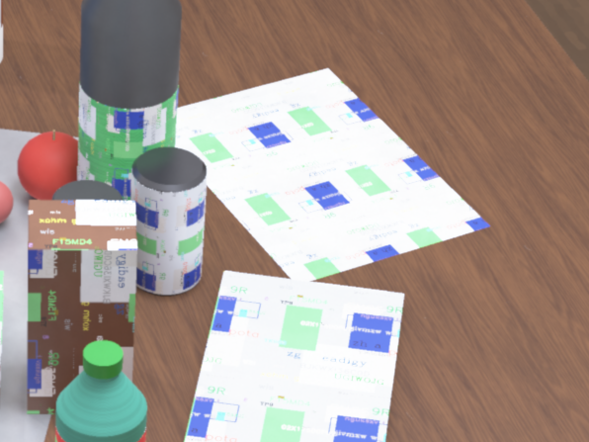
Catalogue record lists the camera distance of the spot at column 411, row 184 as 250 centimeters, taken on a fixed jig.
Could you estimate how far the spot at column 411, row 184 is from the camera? 250 centimeters
